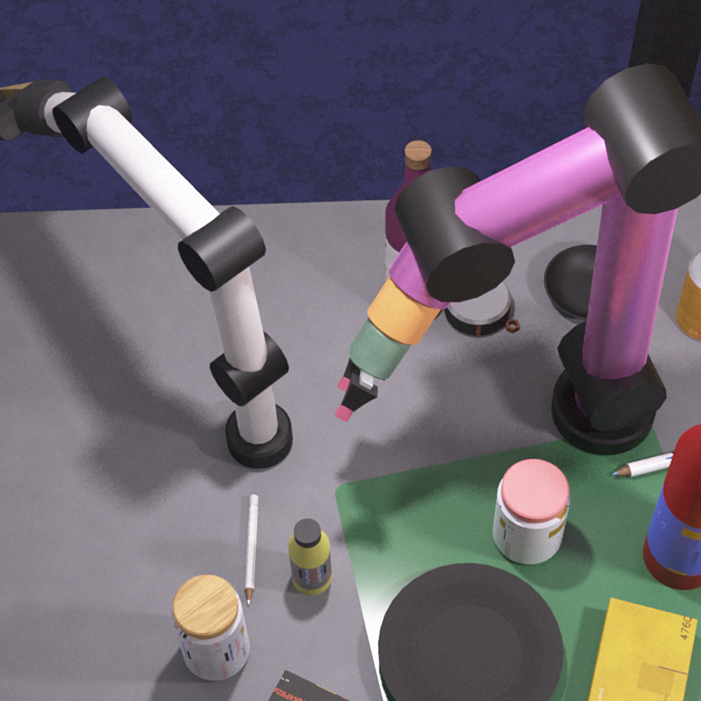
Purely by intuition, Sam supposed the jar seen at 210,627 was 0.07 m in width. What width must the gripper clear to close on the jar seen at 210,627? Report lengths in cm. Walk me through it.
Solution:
Depth ≈ 158.4 cm
Edges: (177, 635), (244, 619)
Apparent size = √((244 − 177)² + (635 − 619)²) = 69 px
Focal length ≈ 1490 px
Actual size = depth × apparent size / focal length = 158.4 × 69 / 1490 = 7.3 cm
